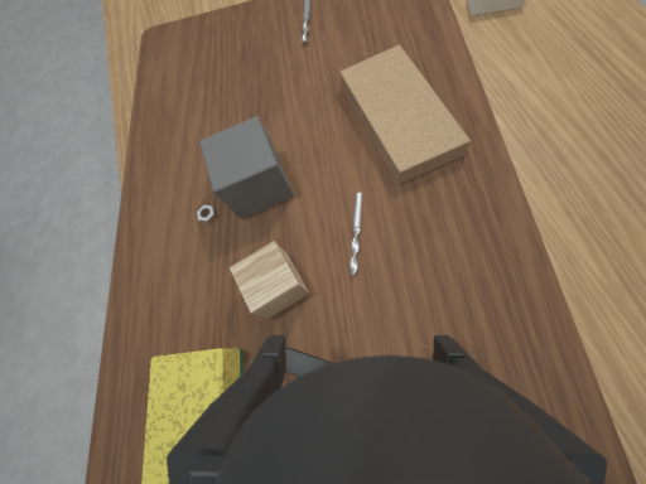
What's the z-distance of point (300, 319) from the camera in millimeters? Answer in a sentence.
It's 262 millimetres away.
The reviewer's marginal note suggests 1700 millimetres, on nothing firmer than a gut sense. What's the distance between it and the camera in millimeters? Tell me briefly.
262 millimetres from the camera.
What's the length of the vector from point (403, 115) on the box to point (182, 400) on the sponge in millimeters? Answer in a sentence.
My estimate is 294 millimetres.
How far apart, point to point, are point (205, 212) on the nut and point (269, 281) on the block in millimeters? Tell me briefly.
123 millimetres
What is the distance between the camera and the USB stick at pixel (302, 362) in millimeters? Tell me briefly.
Roughly 240 millimetres from the viewpoint.
